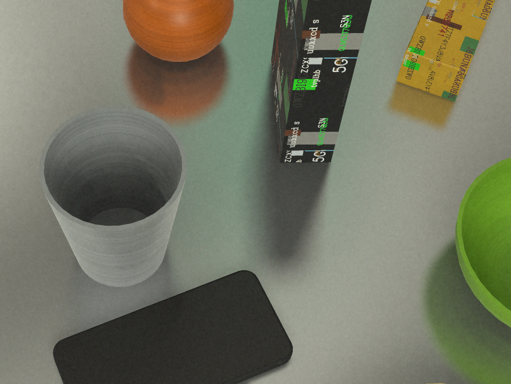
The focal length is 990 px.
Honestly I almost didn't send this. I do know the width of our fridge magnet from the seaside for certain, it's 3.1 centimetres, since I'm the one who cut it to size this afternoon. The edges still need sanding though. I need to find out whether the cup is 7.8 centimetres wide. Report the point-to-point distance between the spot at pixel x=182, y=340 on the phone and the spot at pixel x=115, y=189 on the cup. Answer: 11.5 centimetres
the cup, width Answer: 8.6 centimetres
